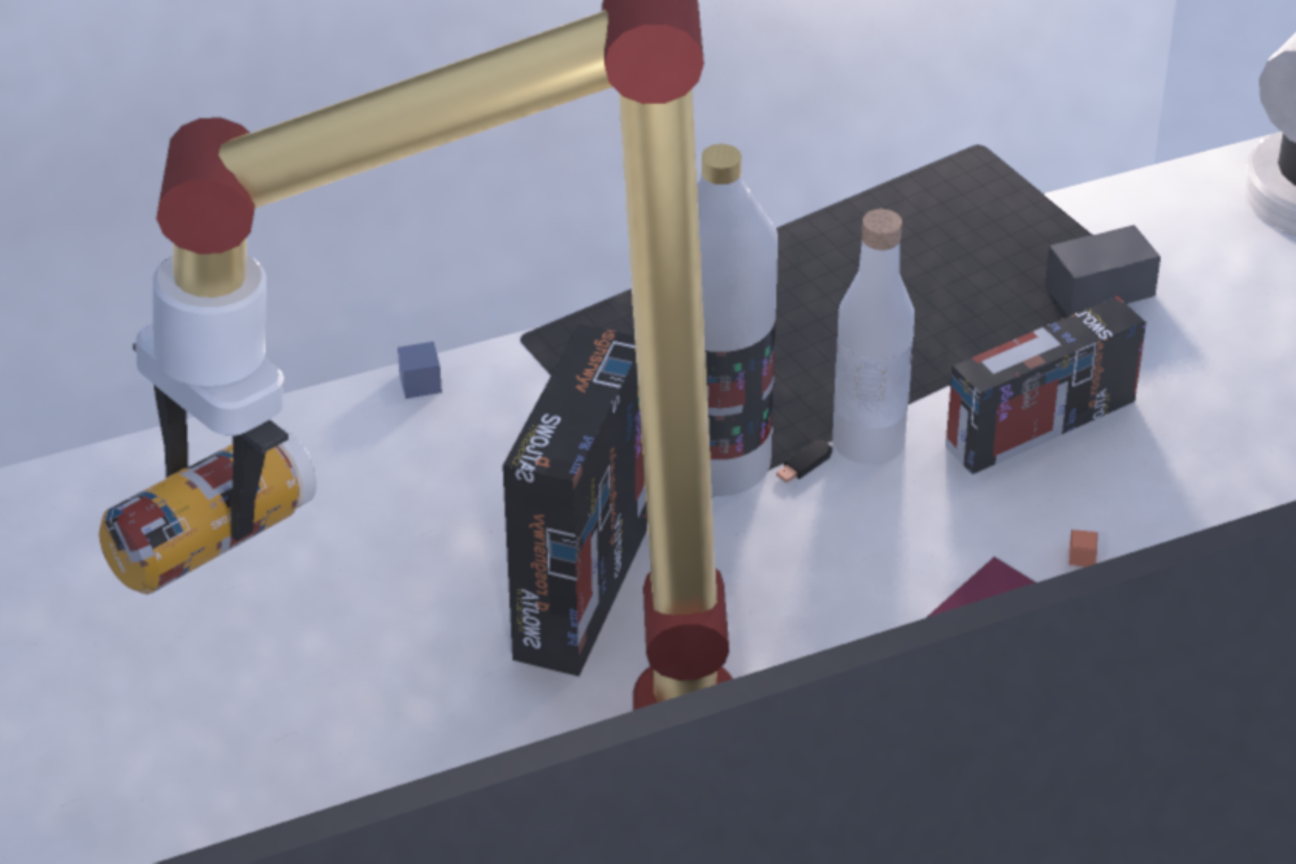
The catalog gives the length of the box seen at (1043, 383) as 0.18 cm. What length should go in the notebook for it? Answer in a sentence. Roughly 0.18 meters. The 0.18 cm figure must have the wrong number or unit.
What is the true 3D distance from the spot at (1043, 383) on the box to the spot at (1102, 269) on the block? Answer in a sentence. The distance is about 0.19 meters.
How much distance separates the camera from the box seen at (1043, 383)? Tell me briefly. Roughly 2.14 meters.
